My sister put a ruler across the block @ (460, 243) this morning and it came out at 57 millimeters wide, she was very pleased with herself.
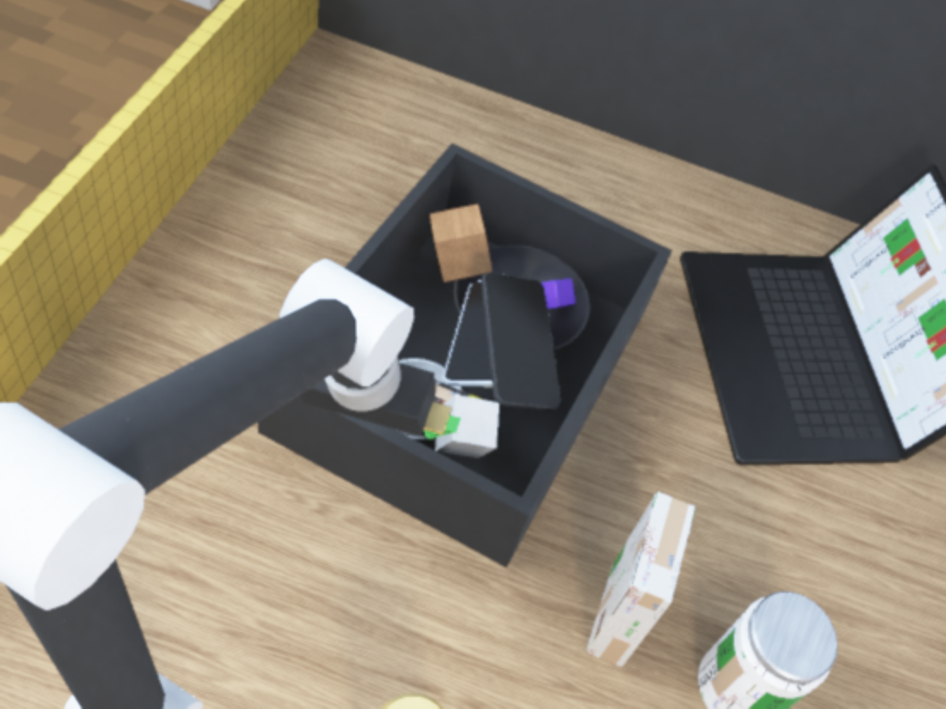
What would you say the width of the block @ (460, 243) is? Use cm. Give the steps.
Physical size = 5.7 cm (given)
No estimate is needed, so the answer is 5.7 cm.
